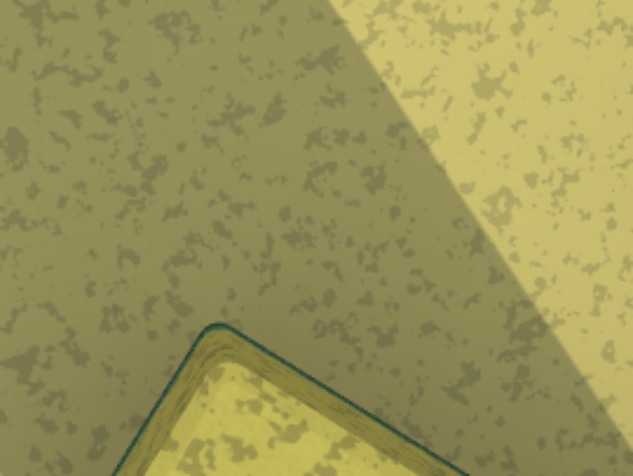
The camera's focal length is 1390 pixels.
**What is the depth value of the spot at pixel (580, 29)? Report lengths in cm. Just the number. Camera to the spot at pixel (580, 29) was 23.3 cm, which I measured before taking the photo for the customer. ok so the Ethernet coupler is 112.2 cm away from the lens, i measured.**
23.3

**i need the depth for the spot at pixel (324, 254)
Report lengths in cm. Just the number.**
23.1

